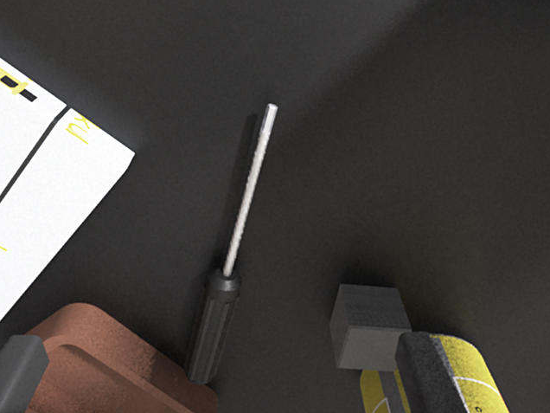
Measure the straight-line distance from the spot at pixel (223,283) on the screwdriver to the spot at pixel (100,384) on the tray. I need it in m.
roughly 0.109 m

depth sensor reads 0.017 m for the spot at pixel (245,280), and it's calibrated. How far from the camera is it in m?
0.017 m can't be right. It looks like about 0.216 m.

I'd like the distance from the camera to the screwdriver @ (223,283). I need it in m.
roughly 0.199 m

